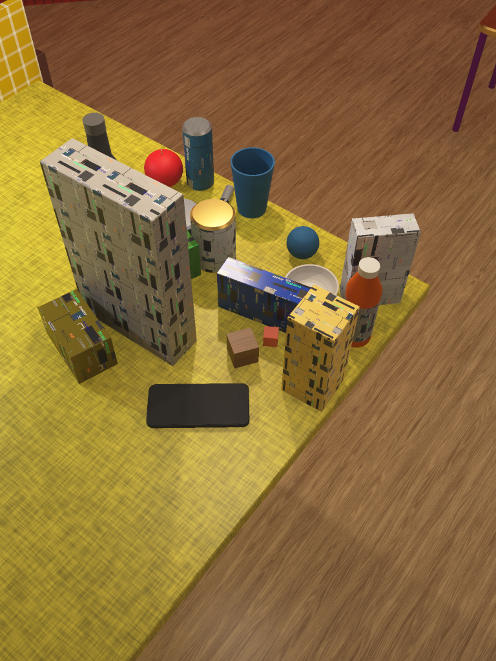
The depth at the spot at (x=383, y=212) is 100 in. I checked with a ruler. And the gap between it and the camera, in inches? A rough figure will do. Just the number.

100

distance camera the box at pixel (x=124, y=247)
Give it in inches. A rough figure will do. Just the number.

35

